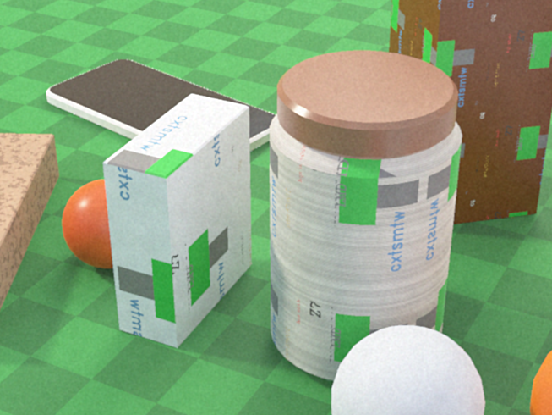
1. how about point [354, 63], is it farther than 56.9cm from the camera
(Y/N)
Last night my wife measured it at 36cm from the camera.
N
